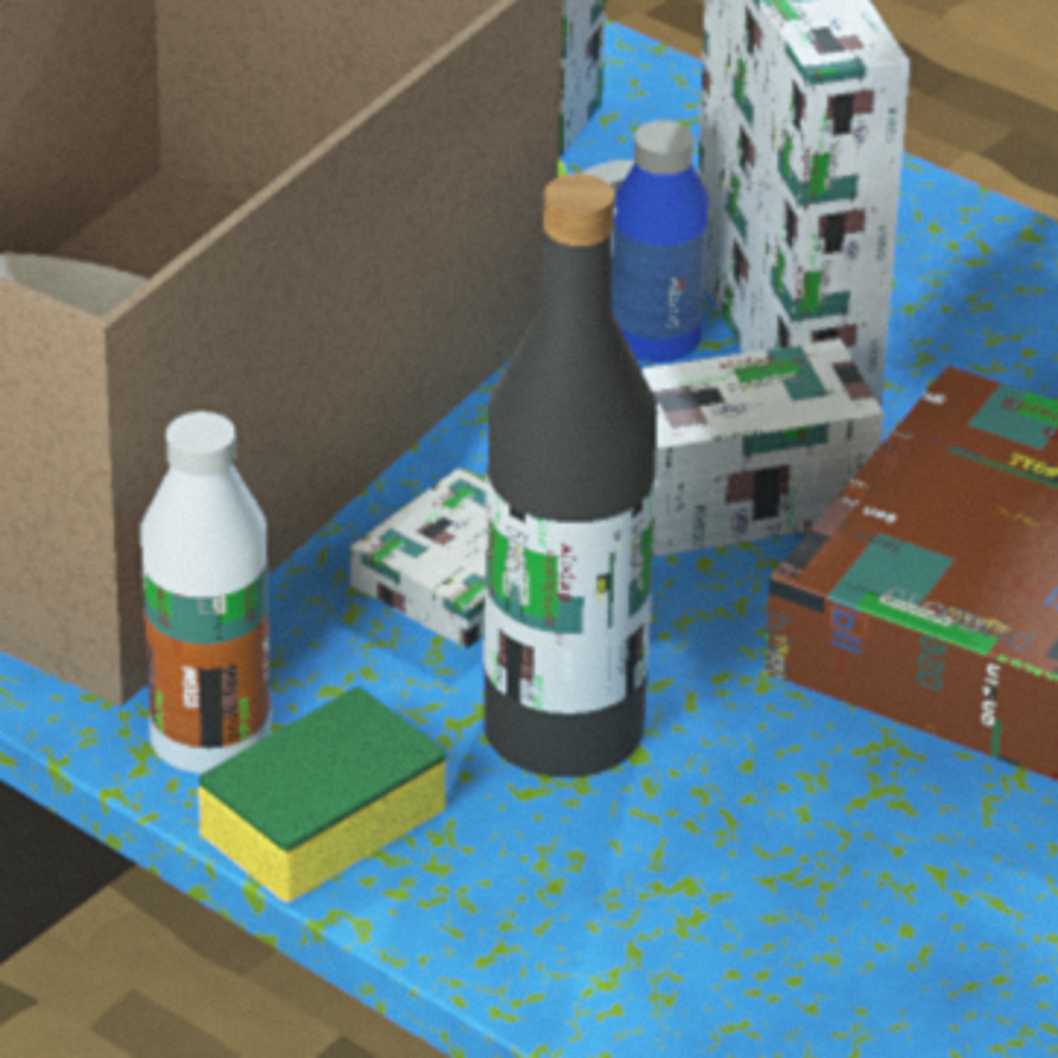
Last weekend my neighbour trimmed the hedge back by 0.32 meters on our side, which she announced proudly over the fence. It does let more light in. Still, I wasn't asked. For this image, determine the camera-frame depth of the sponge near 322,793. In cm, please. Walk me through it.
Physical size ~ 6.9 cm
Edge pixels: (286, 730), (362, 858)
Size in the image = sqrt((362 - 286)**2 + (858 - 730)**2) = 149 px
Focal length ~ 4490 px
Depth = focal length * physical size / size in the image = 4490 * 6.9 / 149 = 207.9 cm
